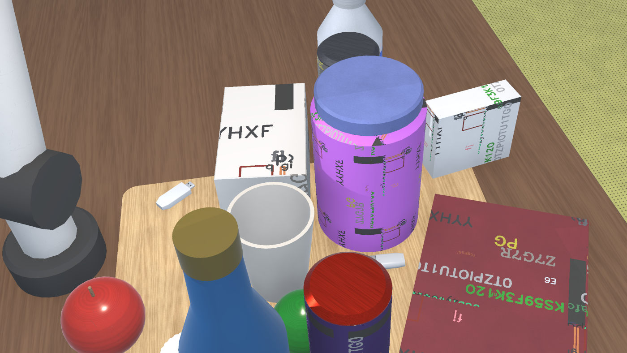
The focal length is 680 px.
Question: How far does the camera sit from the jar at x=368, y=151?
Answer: 0.499 metres

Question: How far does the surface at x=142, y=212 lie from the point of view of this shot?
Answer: 0.636 metres

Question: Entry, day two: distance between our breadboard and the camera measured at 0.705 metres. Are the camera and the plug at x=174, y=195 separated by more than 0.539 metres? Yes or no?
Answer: yes

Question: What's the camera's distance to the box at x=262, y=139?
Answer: 0.586 metres

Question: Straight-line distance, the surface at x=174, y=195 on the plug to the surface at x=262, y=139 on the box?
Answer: 0.113 metres

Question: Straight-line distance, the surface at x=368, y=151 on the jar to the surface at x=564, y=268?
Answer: 0.194 metres

